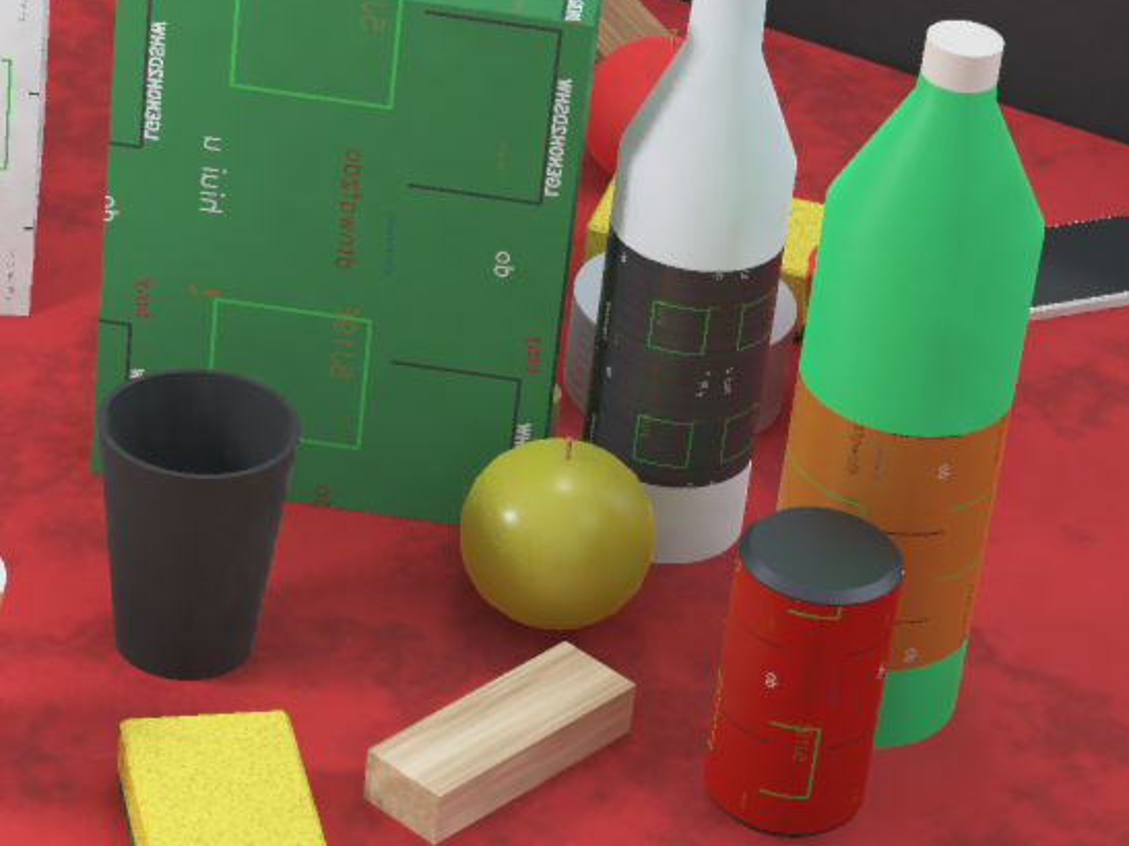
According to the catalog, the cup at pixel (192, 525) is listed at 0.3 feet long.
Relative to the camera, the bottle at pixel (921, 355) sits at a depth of 3.9 feet.
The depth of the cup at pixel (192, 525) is 4 feet.
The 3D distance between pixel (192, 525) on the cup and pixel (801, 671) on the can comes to 0.6 feet.
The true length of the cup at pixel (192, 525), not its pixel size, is 0.3 feet.
